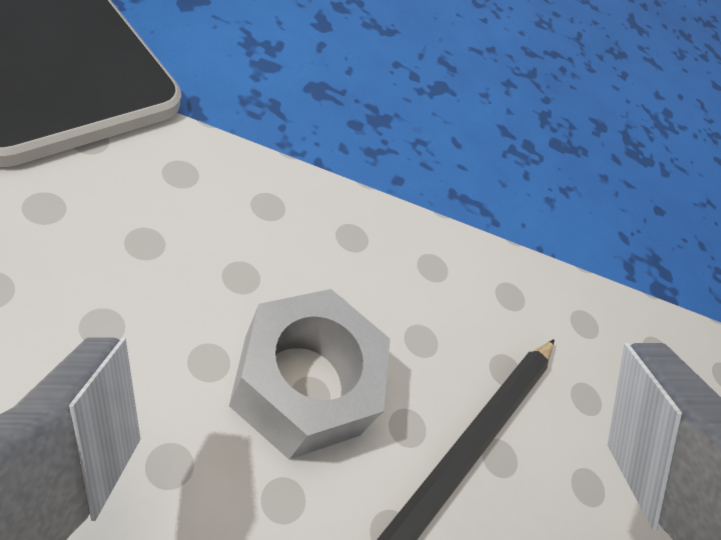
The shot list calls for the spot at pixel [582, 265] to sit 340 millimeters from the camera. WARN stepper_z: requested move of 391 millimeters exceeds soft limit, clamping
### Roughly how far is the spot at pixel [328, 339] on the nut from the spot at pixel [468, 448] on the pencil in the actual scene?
51 millimeters.

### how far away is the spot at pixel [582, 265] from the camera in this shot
258 millimeters.

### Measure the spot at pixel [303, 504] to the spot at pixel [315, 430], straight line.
24 millimeters.

